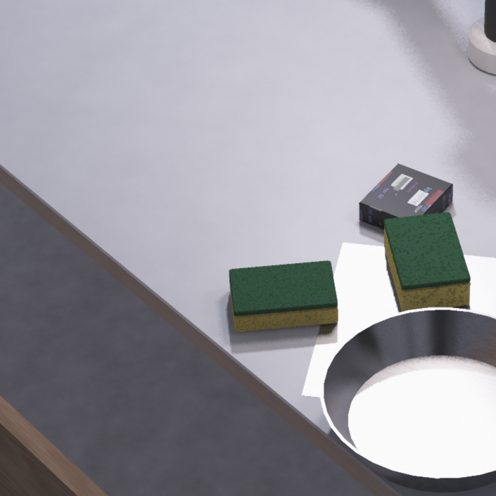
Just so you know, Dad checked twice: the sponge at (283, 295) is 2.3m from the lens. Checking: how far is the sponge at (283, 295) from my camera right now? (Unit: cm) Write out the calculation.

Depth = 230.0 cm (your figure)
Answer: 230.0 cm
